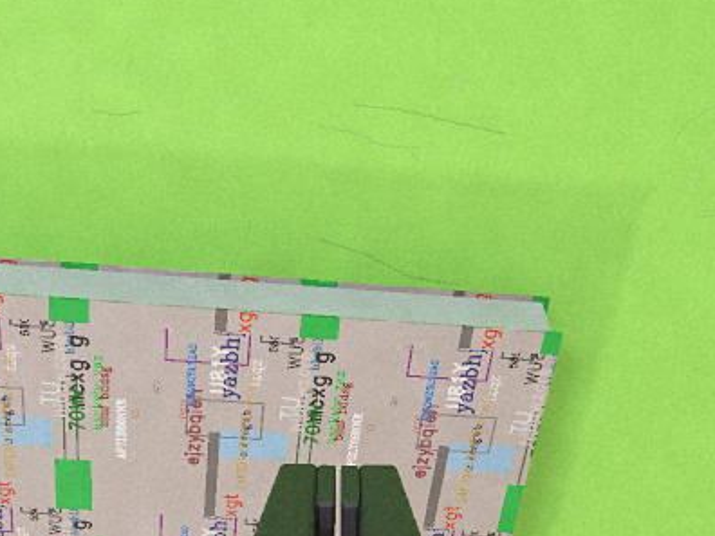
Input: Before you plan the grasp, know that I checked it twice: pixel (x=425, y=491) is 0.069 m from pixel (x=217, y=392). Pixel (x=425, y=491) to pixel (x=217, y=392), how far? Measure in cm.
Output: 6.9 centimetres
